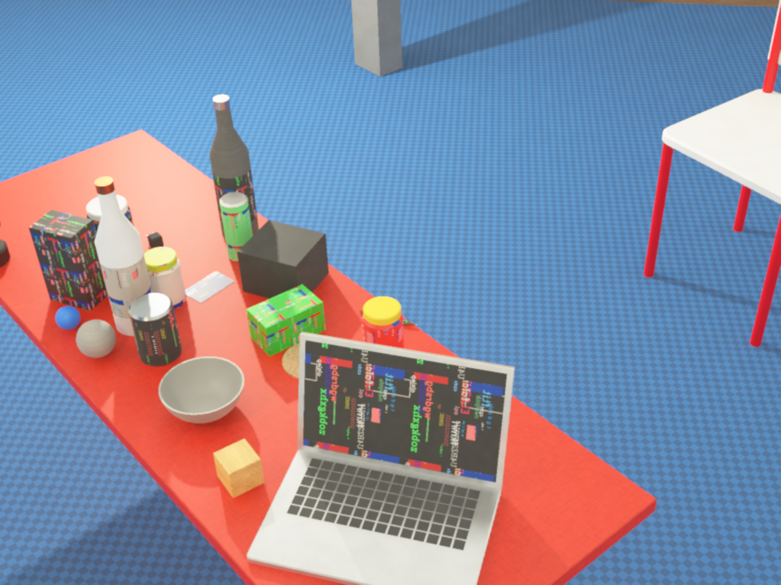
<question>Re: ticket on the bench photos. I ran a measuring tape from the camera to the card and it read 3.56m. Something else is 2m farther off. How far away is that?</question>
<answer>5.56m</answer>
